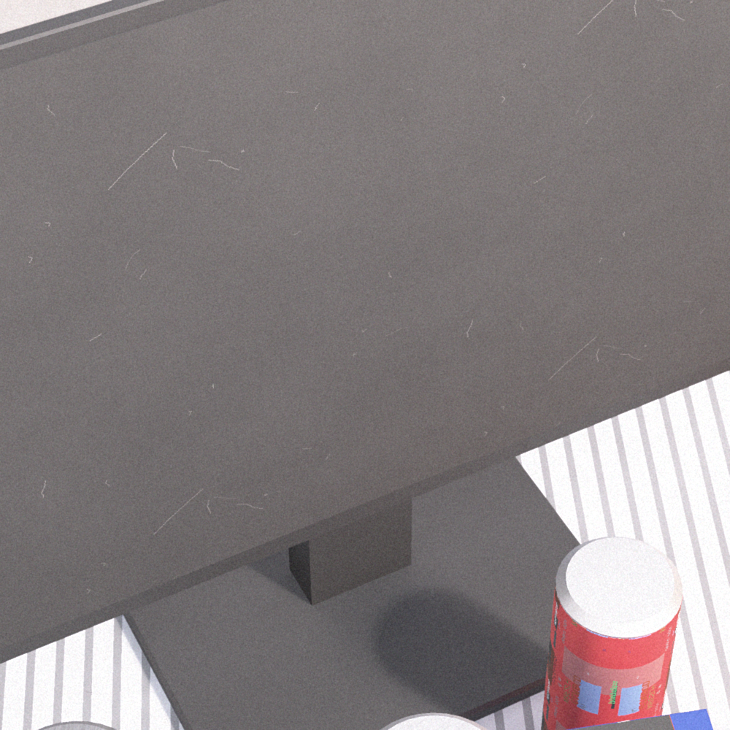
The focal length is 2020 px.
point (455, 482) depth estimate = 104.2 centimeters
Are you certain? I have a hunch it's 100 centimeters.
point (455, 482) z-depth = 104.2 centimeters
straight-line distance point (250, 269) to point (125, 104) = 10.8 centimeters
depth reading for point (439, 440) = 93.1 centimeters
